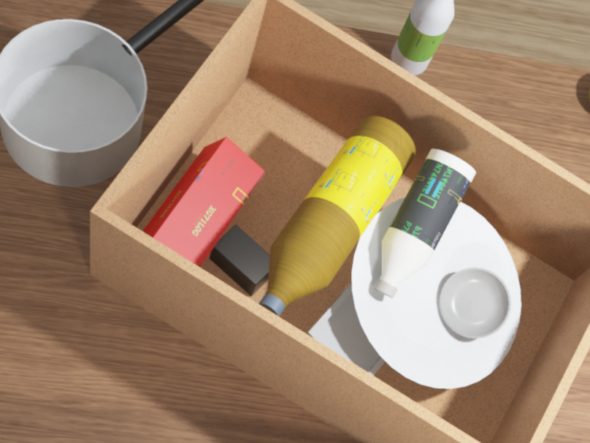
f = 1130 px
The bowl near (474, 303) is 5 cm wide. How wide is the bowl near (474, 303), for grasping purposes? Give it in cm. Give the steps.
Real size ≈ 5.0 cm (given)
So the width is 5.0 cm.
